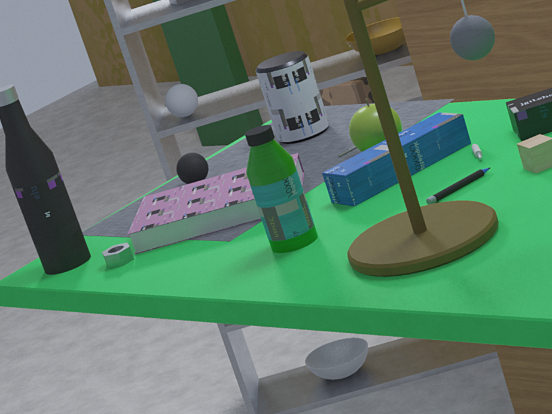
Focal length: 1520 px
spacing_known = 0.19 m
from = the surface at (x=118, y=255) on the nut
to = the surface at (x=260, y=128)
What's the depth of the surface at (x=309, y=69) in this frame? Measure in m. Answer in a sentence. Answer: The camera is 1.47 m from the surface at (x=309, y=69).
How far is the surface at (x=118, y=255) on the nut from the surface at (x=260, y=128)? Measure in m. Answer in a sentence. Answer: I get 0.19 m.
